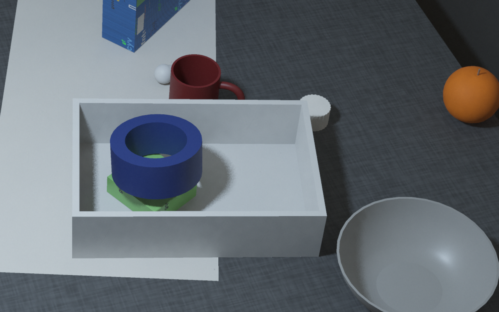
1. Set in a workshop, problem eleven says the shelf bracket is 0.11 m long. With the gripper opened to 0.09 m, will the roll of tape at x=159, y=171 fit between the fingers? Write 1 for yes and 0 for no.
0
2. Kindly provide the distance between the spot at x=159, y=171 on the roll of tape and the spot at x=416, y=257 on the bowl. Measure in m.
A straight line from the spot at x=159, y=171 on the roll of tape to the spot at x=416, y=257 on the bowl would be 0.34 m long.
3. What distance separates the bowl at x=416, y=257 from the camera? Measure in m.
The z-distance from the camera to the bowl at x=416, y=257 is 1.65 m.
